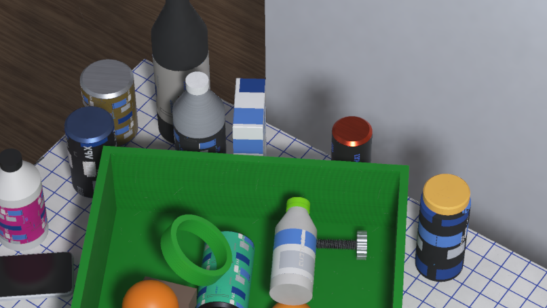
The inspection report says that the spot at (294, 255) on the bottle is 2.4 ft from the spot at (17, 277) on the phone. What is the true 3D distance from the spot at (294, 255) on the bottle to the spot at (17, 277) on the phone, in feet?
2.4 ft
